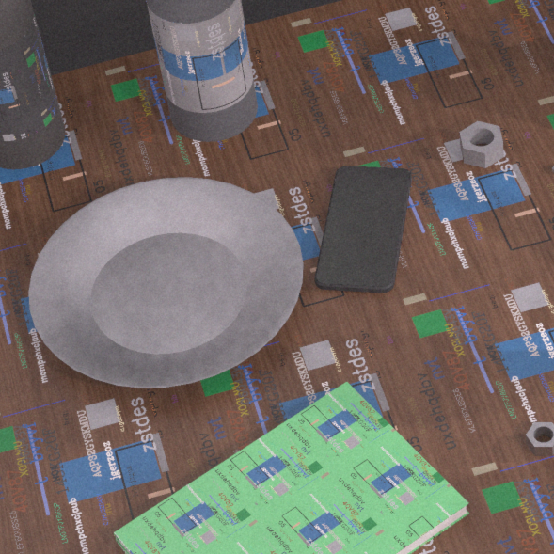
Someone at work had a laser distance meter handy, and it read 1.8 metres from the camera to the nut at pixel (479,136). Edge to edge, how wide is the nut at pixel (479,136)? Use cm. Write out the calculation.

Depth = 180.0 cm (as stated)
Edge pixels: (460, 144), (502, 144)
Apparent size = 502 - 460 = 42 px
Focal length ≈ 1930 px
True size = depth × apparent size / focal length = 180.0 × 42 / 1930 = 3.9 cm
